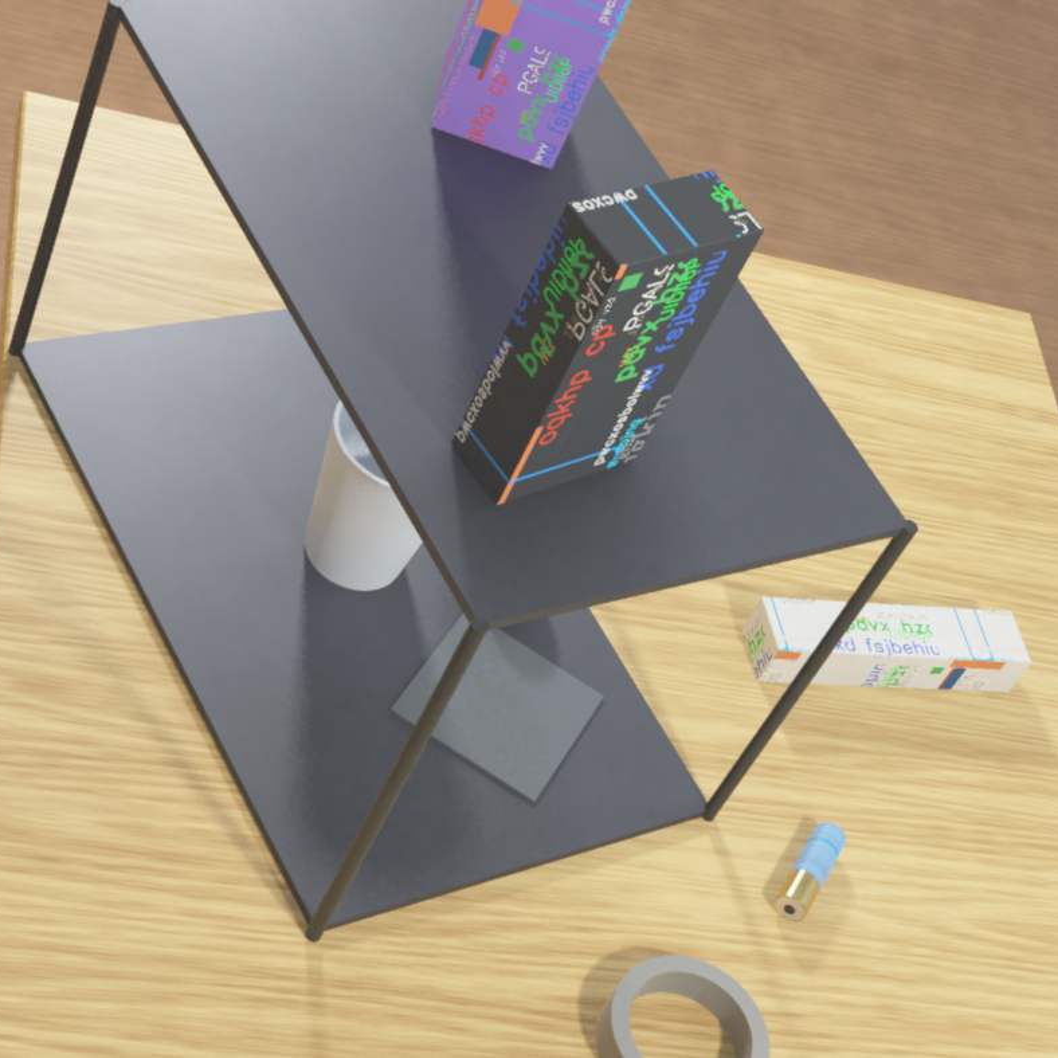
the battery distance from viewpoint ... 1518 millimeters
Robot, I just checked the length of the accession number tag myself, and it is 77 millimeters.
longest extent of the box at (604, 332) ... 189 millimeters
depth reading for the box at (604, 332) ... 1161 millimeters
